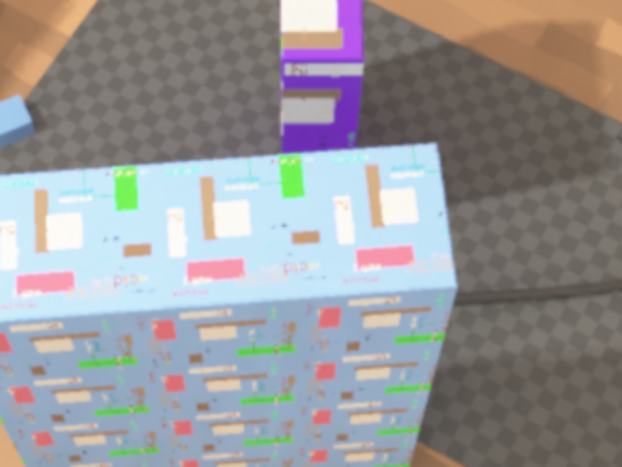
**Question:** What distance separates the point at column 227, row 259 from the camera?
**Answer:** 23 inches.

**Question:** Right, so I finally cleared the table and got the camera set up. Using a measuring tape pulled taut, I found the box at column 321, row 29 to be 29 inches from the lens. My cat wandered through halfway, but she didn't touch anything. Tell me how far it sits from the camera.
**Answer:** 29 inches.

